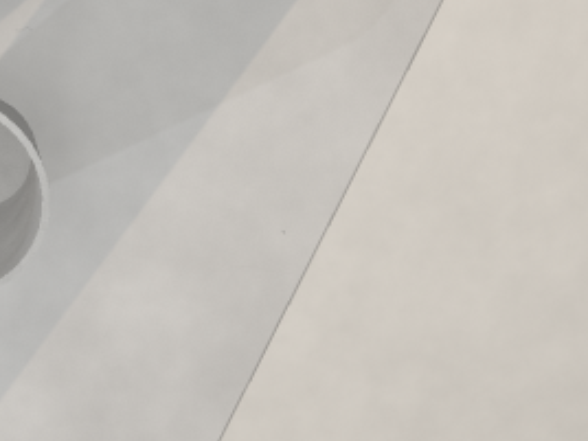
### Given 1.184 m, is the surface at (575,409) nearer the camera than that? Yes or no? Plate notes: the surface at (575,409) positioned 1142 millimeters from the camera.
Yes.

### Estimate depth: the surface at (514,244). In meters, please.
1.083 m.

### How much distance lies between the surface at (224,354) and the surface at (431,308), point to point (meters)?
0.625 m.

